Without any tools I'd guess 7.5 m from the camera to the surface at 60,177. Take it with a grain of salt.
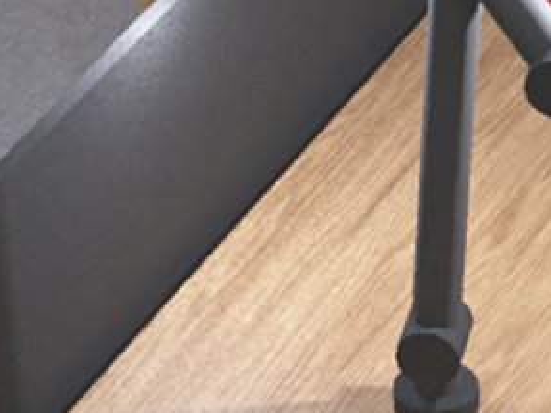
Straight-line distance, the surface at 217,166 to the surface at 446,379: 0.49 m.
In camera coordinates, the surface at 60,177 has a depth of 5.48 m.
